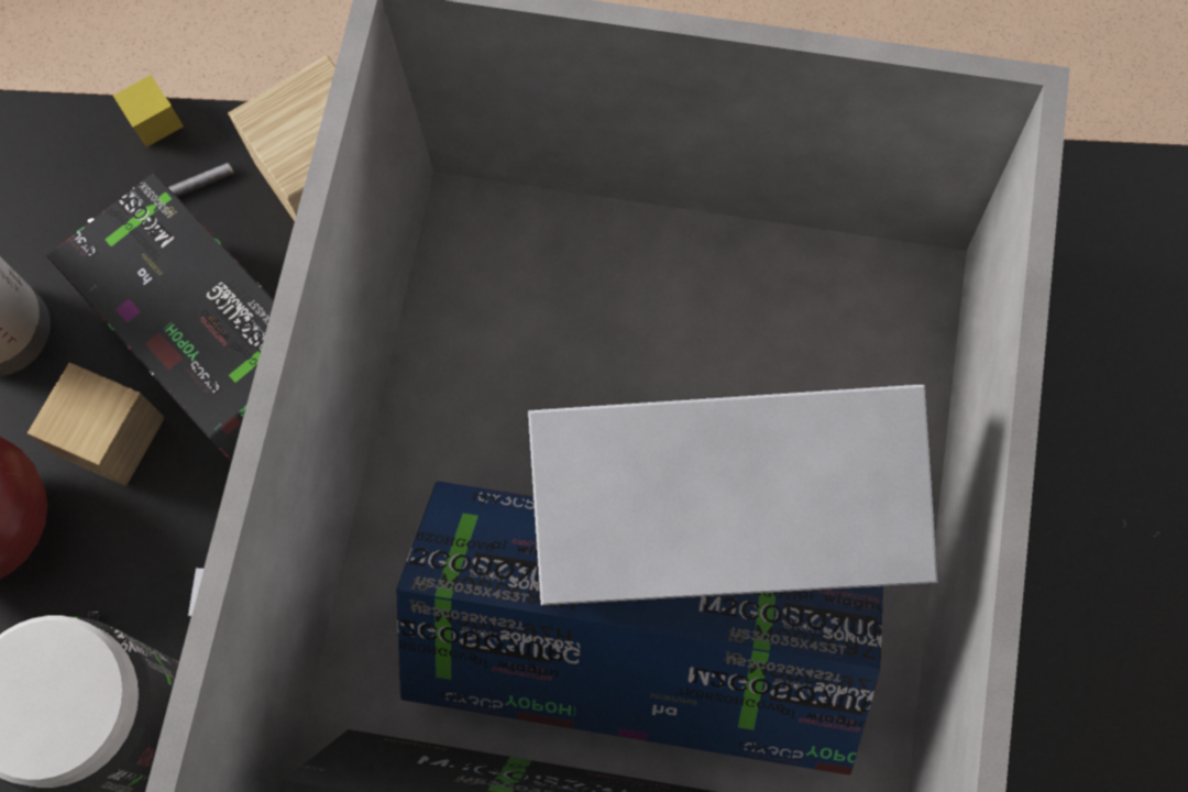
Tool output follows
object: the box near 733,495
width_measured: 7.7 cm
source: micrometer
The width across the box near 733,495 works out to 7.7 cm.
